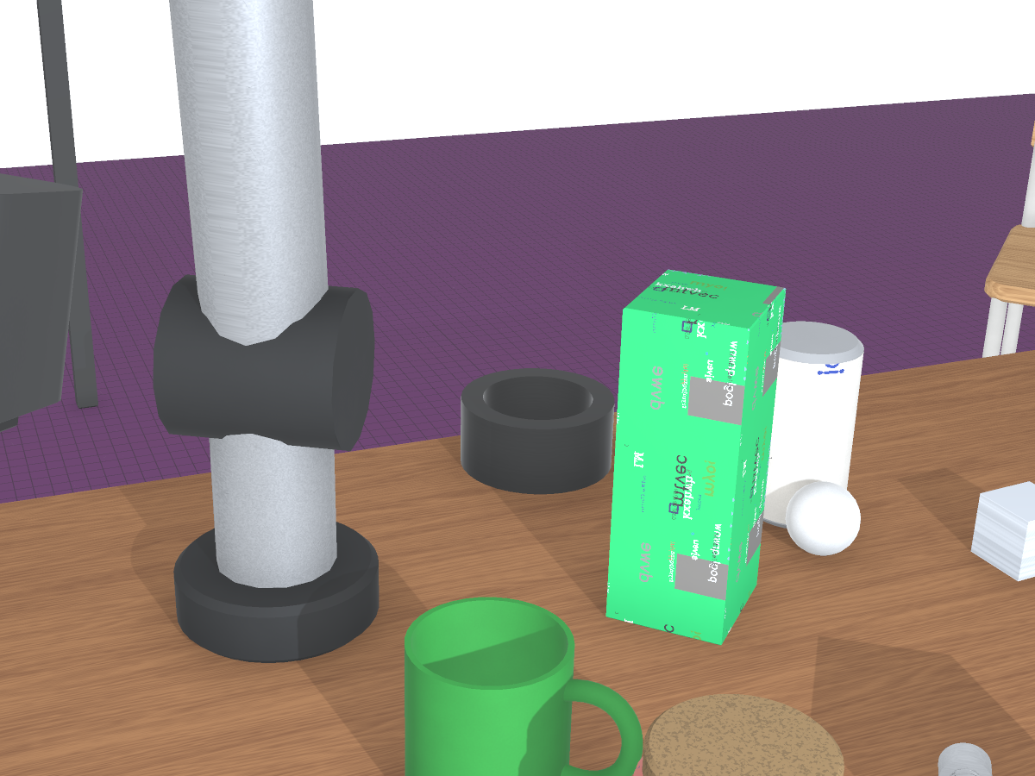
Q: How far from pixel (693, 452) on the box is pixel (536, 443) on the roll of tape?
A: Roughly 20.5 cm.
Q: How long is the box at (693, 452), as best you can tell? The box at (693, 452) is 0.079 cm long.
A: That 0.079 cm doesn't fit this picture. I'd estimate 20.2 cm.
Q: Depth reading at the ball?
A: Roughly 92.1 cm.
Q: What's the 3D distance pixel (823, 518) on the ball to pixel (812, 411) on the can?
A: Roughly 6.8 cm.
